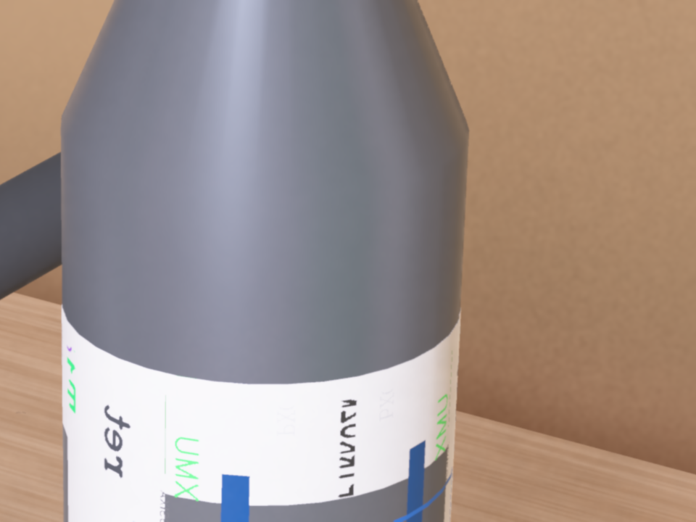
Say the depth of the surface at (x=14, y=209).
24.3in.
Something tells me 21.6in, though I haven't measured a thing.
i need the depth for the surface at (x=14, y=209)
24.3in.
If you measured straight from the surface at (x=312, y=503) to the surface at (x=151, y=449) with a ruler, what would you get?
1.2in.
